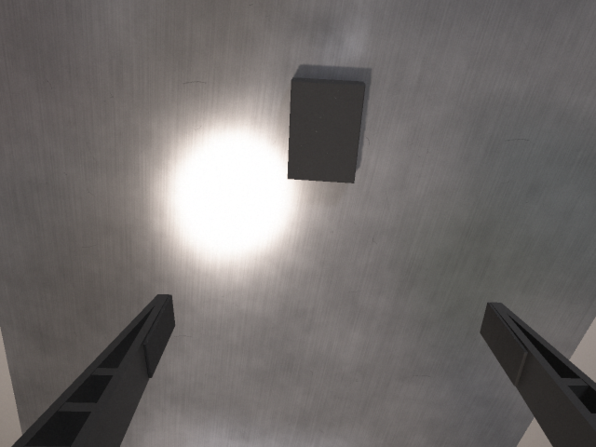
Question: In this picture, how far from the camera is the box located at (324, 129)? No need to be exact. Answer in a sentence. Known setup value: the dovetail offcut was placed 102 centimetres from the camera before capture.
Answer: Measured from the camera, the box located at (324, 129) is 30 centimetres away.

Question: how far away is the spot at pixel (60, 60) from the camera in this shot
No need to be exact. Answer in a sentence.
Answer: Relative to the camera, the spot at pixel (60, 60) sits at a depth of 31 centimetres.

